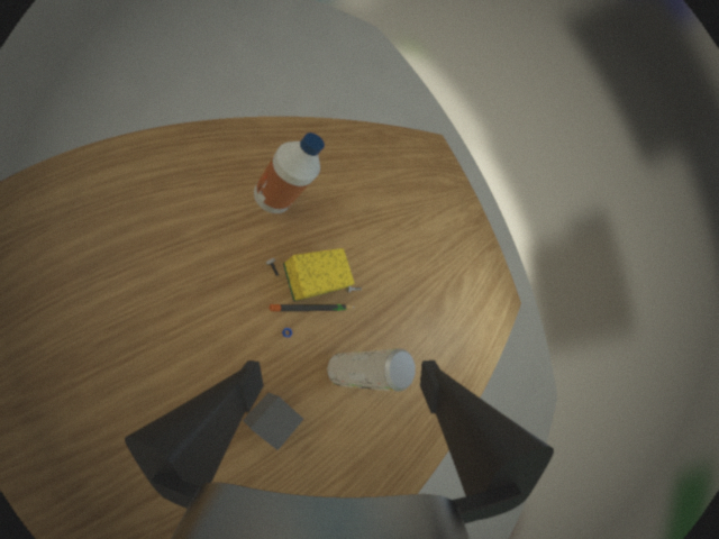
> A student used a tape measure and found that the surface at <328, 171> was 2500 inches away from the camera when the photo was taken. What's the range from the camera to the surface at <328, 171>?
That 2500 inches doesn't fit this picture. I'd estimate 19.8 inches.
